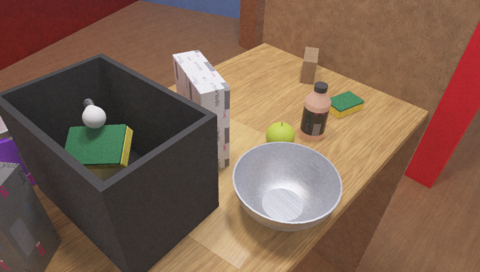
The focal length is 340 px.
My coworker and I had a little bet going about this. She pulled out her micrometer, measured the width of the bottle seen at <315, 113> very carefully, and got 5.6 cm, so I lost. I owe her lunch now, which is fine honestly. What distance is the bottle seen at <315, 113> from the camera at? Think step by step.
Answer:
True span = 5.6 cm (from the question)
Edge pixels: (303, 108), (328, 113)
Span in the image = √((328 - 303)² + (113 - 108)²) = 25 px
Distance from the camera = focal length × true span / span in the image = 340 × 5.6 / 25 = 76.2 cm
